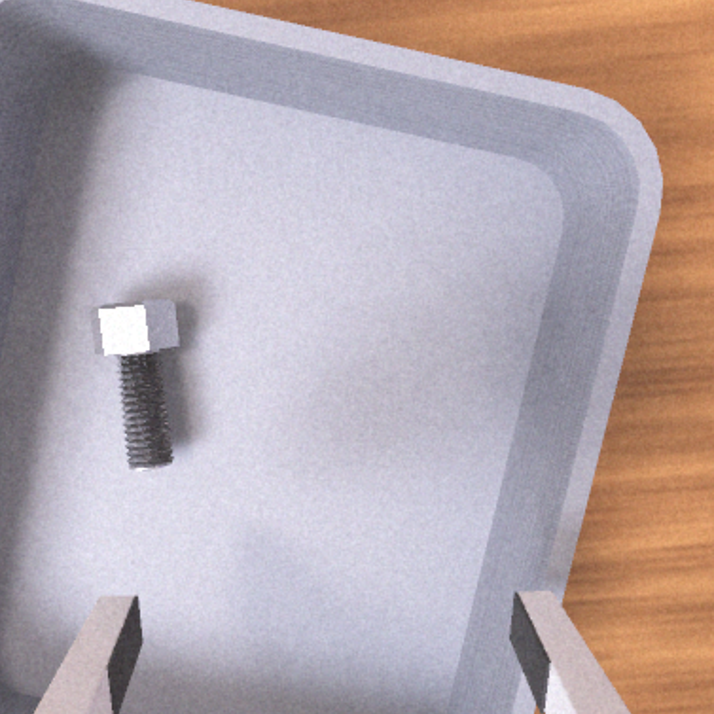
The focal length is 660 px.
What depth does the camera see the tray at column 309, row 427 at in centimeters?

It's roughly 17.8 centimetres from the lens.

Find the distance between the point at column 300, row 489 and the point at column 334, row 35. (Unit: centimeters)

11.2 centimetres

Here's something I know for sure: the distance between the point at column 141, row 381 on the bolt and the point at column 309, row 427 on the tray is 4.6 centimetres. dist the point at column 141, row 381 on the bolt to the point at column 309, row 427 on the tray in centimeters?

I get 4.6 centimetres.

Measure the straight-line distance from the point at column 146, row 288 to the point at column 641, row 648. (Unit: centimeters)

17 centimetres

